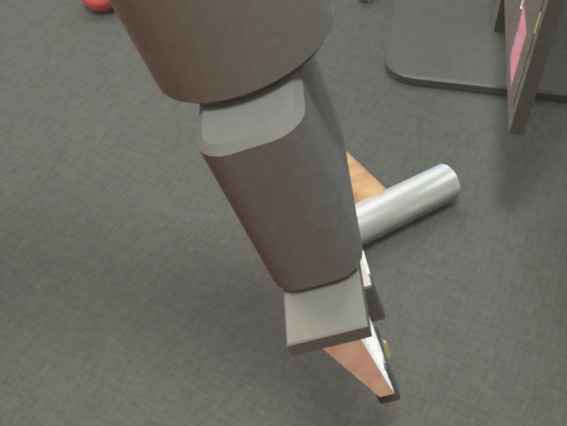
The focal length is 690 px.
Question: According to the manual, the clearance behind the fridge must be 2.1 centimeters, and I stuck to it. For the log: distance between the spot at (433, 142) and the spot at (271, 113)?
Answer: 38 centimeters

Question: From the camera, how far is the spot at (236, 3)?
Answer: 15.8 centimeters

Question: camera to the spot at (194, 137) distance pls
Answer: 53.6 centimeters

